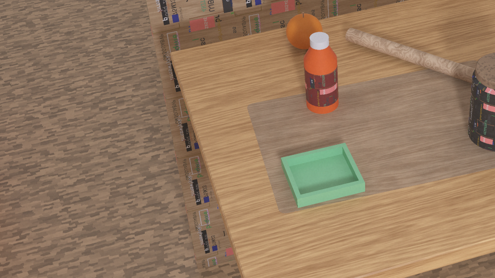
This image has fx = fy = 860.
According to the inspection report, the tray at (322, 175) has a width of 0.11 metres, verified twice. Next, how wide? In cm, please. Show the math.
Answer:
True size = 11.0 cm (as stated)
There's nothing to calculate: the width is 11.0 cm.
